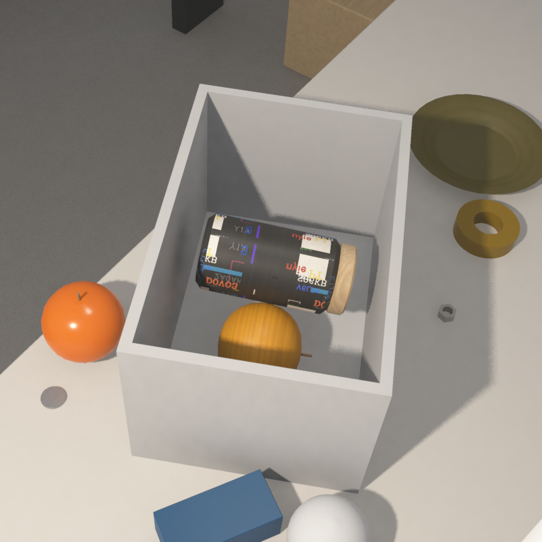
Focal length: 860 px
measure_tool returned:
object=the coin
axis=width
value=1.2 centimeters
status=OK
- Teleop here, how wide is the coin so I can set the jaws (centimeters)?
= 1.2
